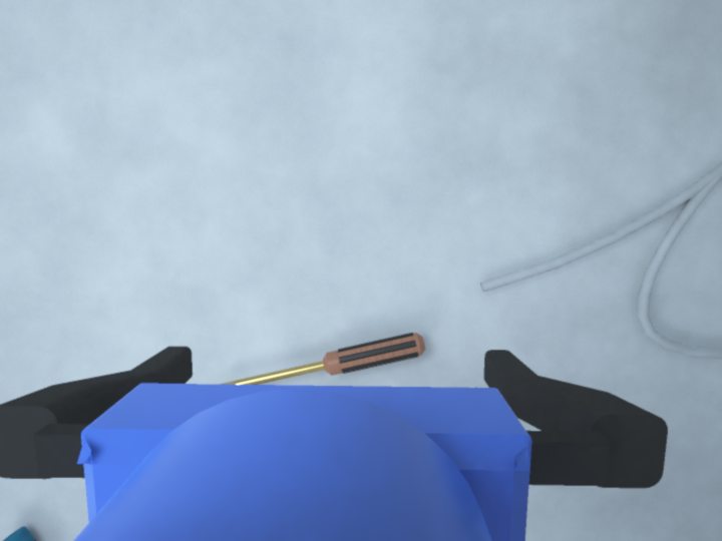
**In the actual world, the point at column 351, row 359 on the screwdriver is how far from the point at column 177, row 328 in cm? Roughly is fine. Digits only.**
11

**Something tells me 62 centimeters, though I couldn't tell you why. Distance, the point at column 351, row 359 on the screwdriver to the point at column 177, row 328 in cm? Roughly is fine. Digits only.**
11

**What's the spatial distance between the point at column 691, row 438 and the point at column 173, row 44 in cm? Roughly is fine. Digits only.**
39

